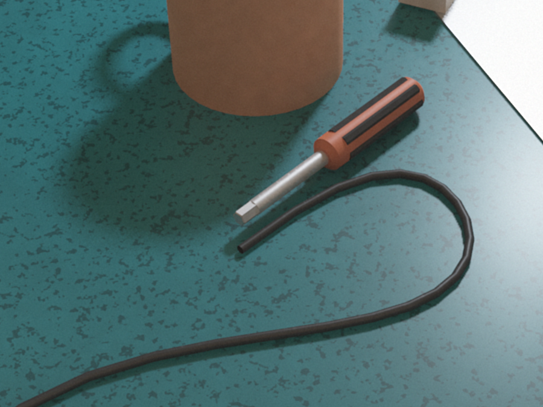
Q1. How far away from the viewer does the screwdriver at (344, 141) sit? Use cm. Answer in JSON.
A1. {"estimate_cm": 69.1}

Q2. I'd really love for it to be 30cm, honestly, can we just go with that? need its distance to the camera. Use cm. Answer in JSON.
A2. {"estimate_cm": 69.1}

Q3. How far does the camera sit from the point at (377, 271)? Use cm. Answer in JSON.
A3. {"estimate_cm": 65}

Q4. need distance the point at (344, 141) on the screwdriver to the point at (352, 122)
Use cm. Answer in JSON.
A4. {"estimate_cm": 1.3}

